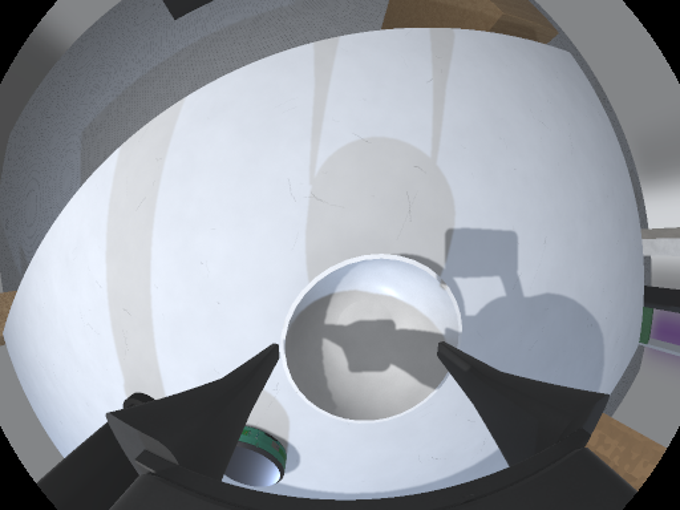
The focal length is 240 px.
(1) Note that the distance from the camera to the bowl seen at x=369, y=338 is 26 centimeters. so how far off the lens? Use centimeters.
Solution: 26 centimeters
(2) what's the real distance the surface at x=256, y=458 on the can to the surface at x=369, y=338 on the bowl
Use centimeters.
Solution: 23 centimeters
